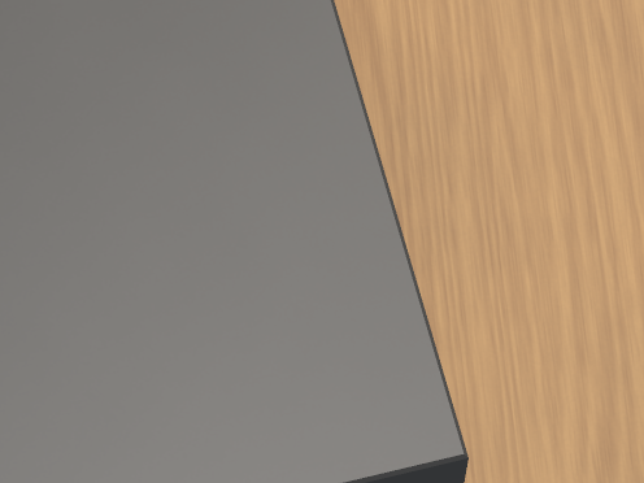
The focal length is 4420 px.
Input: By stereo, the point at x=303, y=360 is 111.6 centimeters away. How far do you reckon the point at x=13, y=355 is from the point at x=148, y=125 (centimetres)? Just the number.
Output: 7.2
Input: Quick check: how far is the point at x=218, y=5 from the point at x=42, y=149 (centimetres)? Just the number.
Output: 6.1
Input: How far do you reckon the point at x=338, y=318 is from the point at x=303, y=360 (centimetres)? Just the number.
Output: 1.4
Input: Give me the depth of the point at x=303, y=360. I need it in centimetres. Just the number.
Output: 111.6
